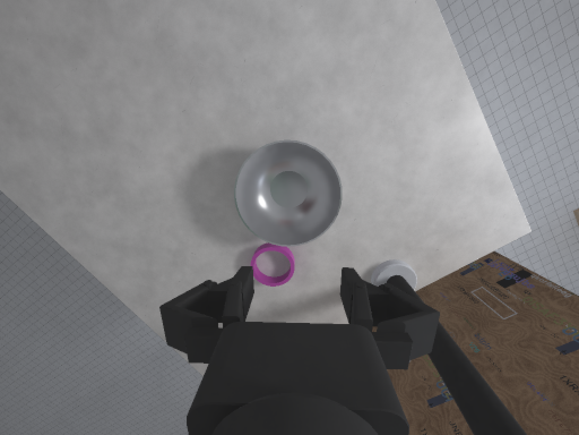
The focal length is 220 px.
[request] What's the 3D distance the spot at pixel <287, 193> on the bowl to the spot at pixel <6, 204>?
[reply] They're about 198 cm apart.
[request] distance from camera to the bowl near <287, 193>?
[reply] Approximately 43 cm.
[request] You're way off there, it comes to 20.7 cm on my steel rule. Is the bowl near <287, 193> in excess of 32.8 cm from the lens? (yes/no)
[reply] No
